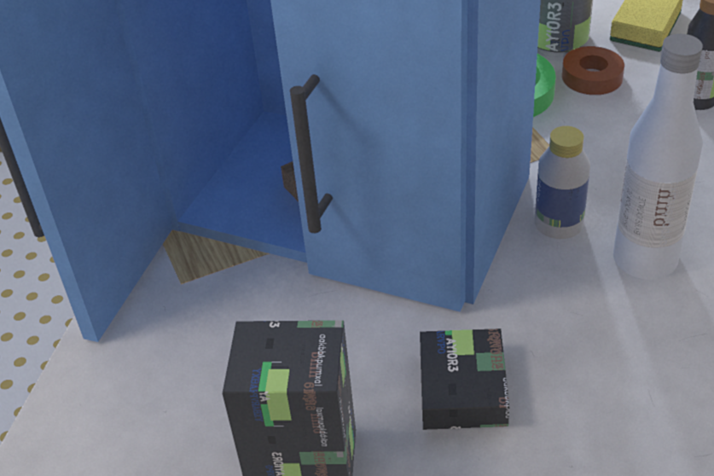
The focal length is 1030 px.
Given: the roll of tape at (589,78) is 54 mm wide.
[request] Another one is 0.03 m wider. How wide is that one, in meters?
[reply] That would be 0.084 m.
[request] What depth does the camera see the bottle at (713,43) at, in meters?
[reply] The z-distance from the camera to the bottle at (713,43) is 0.862 m.
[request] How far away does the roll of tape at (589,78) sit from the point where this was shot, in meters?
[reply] Measured from the camera, the roll of tape at (589,78) is 0.919 m away.
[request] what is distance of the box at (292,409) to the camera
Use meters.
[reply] The z-distance from the camera to the box at (292,409) is 0.564 m.
